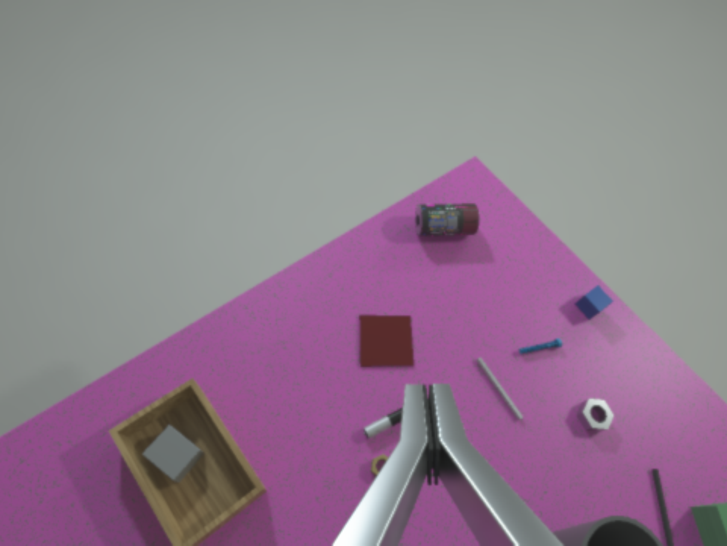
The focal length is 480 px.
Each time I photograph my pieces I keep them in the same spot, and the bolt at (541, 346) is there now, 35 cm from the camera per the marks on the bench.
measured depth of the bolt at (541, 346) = 35 cm
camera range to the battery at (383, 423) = 31 cm
